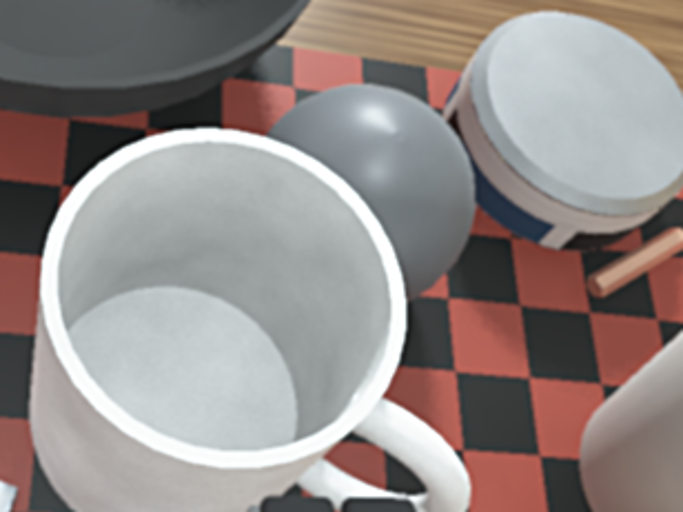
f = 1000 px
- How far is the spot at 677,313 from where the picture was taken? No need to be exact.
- Around 37 cm.
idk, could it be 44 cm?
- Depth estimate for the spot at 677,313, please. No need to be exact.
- Around 37 cm.
